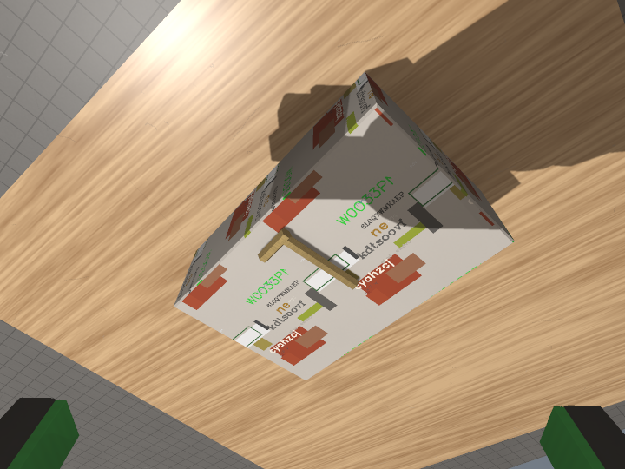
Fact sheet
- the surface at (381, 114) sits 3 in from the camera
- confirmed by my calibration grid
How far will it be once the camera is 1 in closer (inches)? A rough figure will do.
2 in
